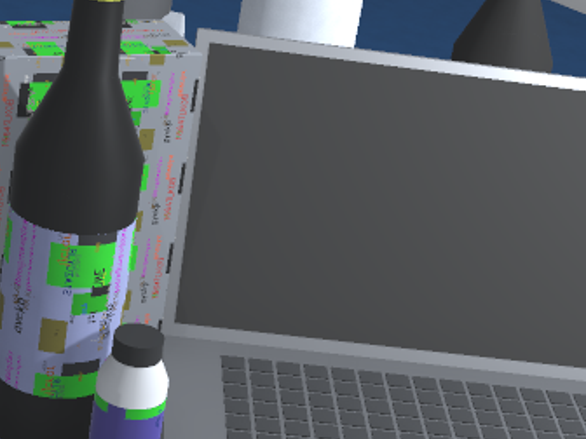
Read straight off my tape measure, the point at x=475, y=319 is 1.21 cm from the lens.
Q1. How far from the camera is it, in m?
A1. I think there's been a mix-up: it looks like 1.21 m, not 1.21 cm.

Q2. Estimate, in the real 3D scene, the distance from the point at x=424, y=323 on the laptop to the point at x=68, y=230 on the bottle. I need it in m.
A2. 0.318 m.

